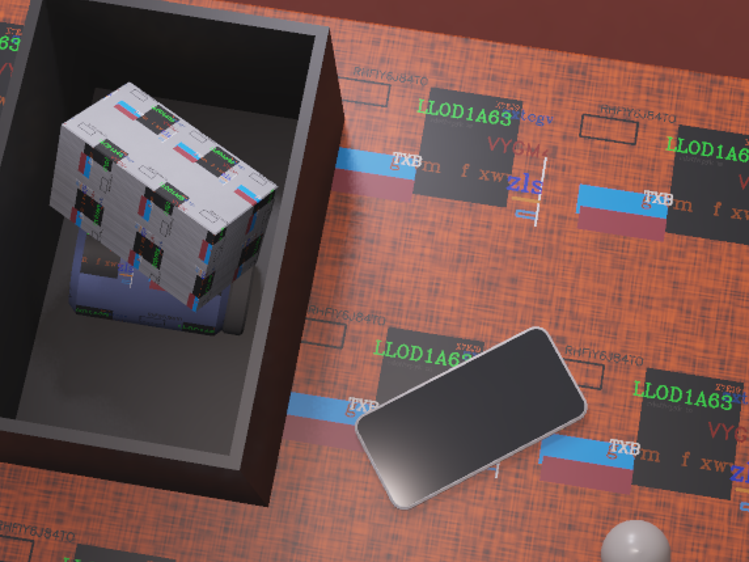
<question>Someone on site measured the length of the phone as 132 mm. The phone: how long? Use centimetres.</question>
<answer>13.2 cm, as you mentioned.</answer>
